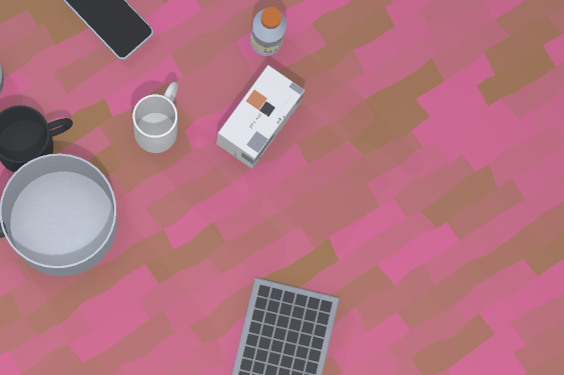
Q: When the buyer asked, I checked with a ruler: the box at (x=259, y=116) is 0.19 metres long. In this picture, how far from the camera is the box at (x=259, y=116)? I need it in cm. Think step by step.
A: Real size ≈ 19.0 cm (from the question)
Edges: (232, 154), (287, 78)
Size in pixels = √((287 - 232)² + (154 - 78)²) = 94 px
Focal length ≈ 1380 px
Depth = focal length × real size / size in pixels = 1380 × 19.0 / 94 = 278.9 cm
